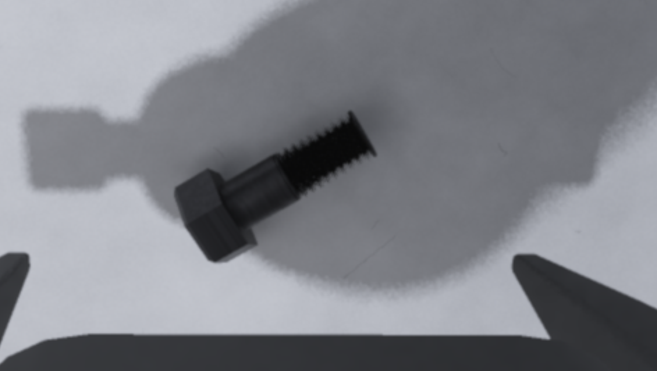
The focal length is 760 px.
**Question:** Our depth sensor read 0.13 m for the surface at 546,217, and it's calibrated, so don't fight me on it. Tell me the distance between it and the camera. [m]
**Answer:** 0.13 metres

